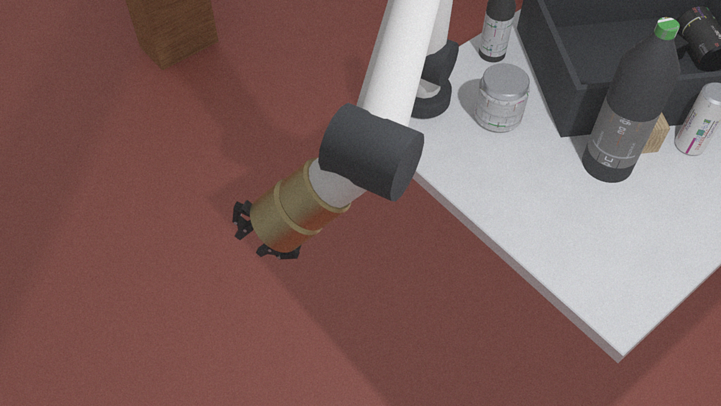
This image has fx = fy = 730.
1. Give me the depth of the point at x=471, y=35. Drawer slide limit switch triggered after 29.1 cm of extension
Approx. 273.3 cm
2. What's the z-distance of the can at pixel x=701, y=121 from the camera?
Approx. 122.5 cm
